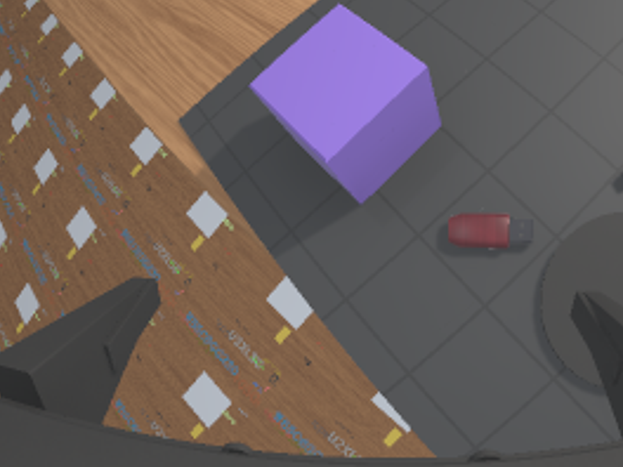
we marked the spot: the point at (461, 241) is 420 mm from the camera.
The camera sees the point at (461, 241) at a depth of 420 mm.
